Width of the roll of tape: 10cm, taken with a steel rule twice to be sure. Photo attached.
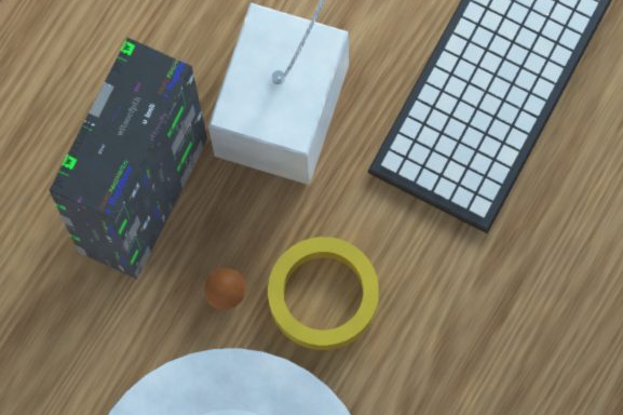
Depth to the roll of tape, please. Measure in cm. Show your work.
Real size = 10.0 cm (your figure)
Edges: (268, 293), (378, 293)
Size in the image = 378 - 268 = 110 px
Focal length ≈ 2470 px
Depth = focal length · real size / size in the image = 2470 · 10.0 / 110 = 224.5 cm
